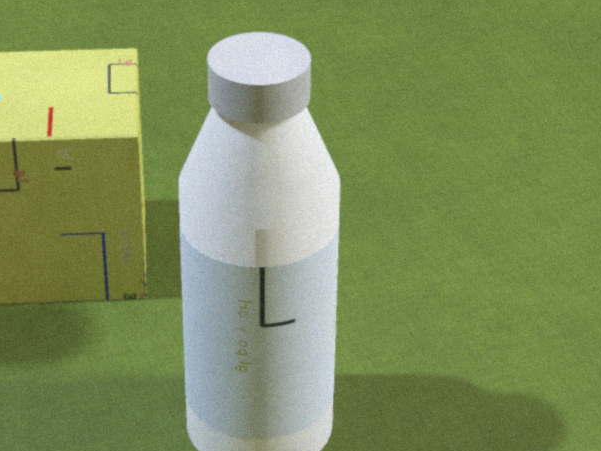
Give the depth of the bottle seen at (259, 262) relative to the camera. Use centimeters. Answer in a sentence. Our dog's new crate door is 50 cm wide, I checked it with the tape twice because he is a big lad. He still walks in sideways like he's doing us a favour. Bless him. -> The range from the camera to the bottle seen at (259, 262) is 53.2 cm.
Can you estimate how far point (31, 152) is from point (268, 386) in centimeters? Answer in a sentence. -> The segment joining point (268, 386) and point (31, 152) has a length of 12.5 cm.
